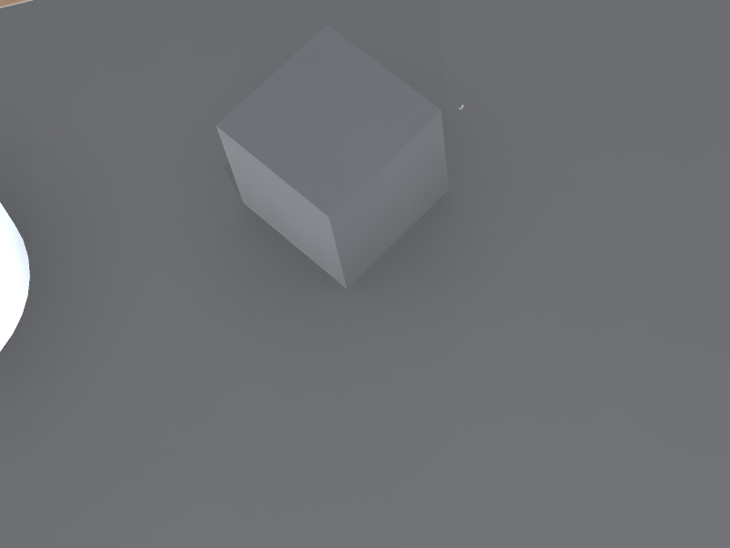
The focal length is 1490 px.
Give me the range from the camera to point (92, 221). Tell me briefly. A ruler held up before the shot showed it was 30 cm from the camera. The depth is 30 cm.
